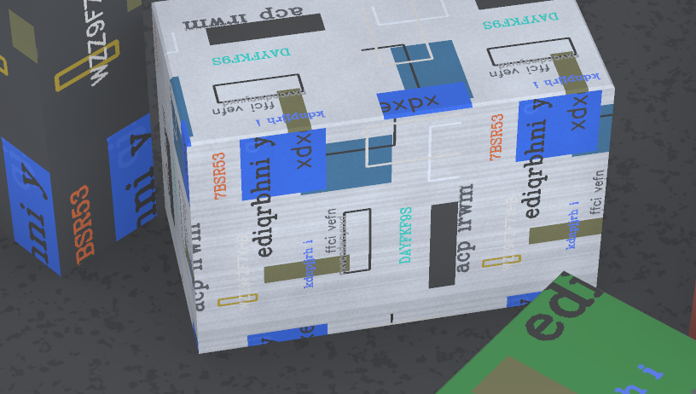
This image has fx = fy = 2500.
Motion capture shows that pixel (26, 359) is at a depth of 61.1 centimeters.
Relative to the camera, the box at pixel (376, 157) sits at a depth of 58 centimeters.
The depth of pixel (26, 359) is 61.1 centimeters.
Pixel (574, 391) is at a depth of 53.9 centimeters.
